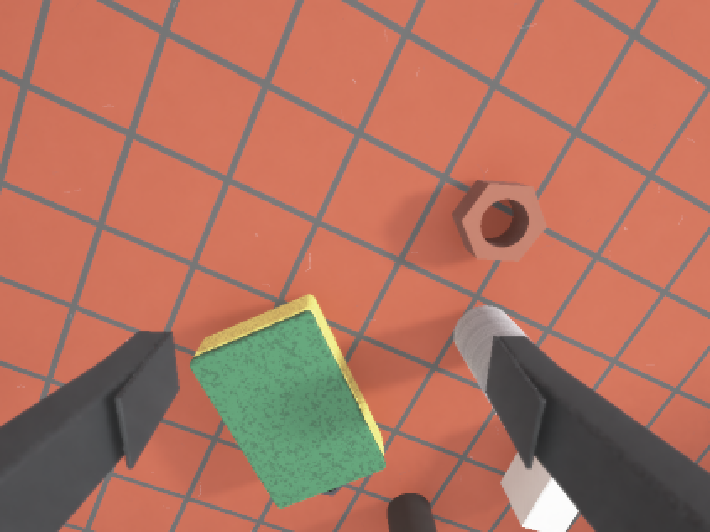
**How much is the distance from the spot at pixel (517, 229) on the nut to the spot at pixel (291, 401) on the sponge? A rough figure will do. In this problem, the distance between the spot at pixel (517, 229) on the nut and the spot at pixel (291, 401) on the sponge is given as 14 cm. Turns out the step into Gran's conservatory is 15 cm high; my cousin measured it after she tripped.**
14 cm

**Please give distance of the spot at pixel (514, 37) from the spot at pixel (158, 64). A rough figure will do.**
16 cm

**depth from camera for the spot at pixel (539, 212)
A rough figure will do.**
21 cm

